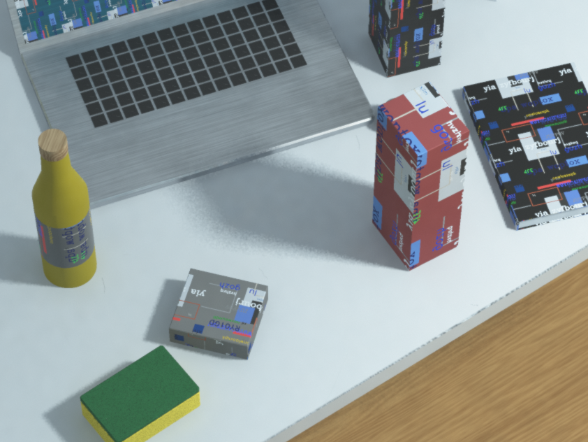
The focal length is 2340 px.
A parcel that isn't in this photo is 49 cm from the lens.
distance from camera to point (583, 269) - 333 cm
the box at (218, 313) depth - 254 cm
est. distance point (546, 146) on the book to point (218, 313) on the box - 44 cm
